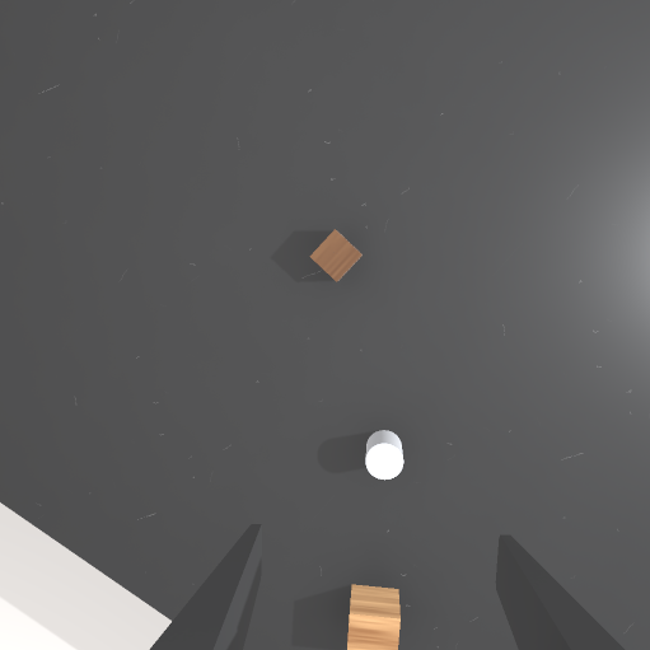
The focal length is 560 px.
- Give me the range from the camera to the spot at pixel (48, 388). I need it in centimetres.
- 35.7 cm.
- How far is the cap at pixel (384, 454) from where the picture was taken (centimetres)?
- 31.7 cm.
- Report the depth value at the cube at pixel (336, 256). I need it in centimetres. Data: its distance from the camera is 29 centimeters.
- 29 cm.
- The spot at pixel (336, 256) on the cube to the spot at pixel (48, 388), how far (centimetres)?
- 18.9 cm.
